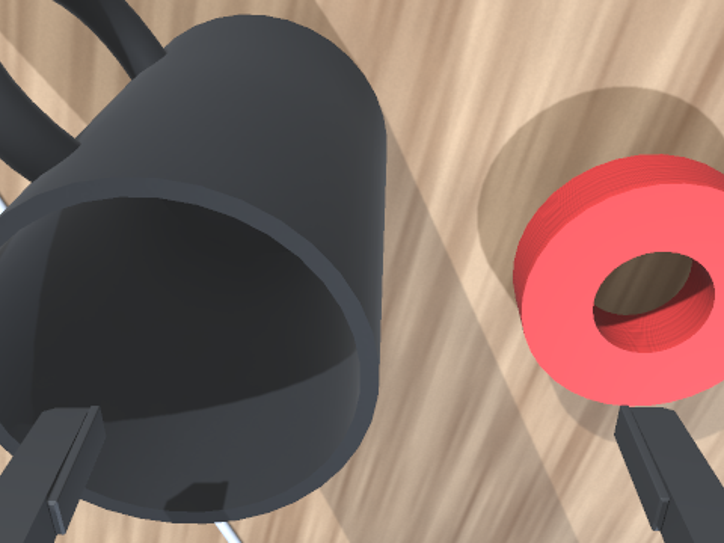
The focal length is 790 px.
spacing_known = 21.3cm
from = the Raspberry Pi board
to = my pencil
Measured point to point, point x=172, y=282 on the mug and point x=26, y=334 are 5.5cm apart.
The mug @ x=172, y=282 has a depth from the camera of 19.7cm.
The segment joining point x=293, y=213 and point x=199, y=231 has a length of 11cm.
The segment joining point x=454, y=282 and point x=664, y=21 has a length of 8.8cm.
